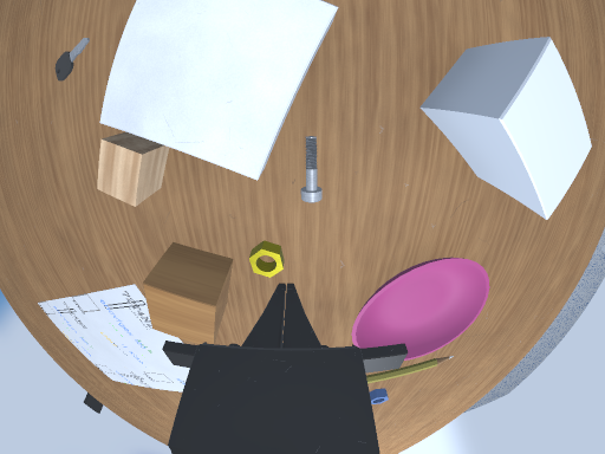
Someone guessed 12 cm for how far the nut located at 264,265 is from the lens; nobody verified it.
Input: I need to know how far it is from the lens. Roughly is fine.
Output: approx. 15 cm
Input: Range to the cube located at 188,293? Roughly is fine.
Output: approx. 12 cm
